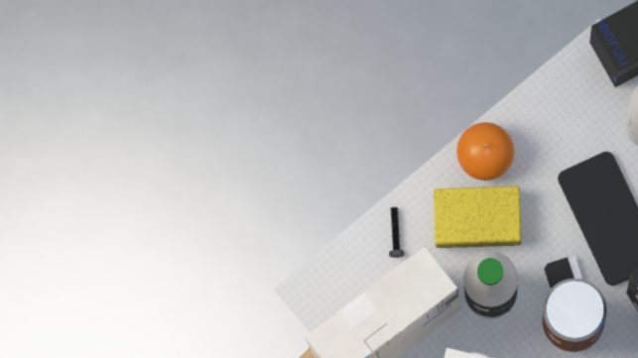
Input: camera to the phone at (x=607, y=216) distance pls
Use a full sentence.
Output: The distance from the camera to the phone at (x=607, y=216) is 422 cm.
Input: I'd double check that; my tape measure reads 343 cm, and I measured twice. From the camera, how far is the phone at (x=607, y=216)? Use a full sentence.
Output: Relative to the camera, the phone at (x=607, y=216) sits at a depth of 343 cm.
